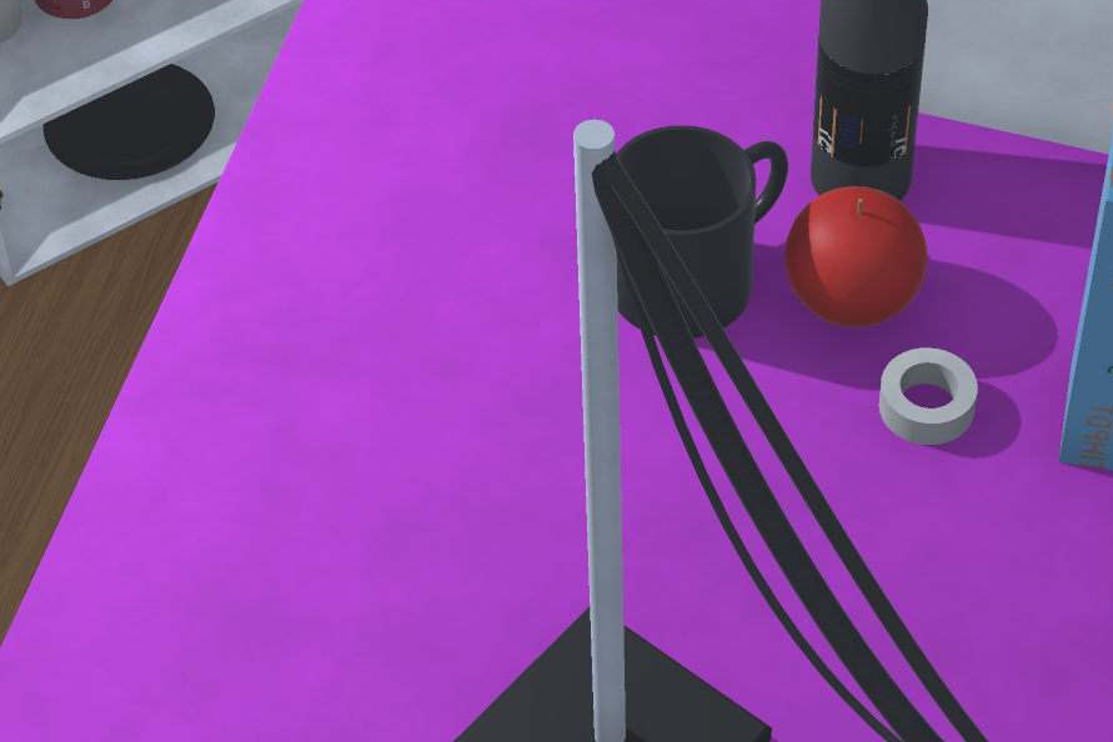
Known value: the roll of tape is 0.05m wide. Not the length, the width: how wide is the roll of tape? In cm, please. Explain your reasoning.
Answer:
Actual size: about 5.0 cm (as stated)
Answer: 5.0 cm
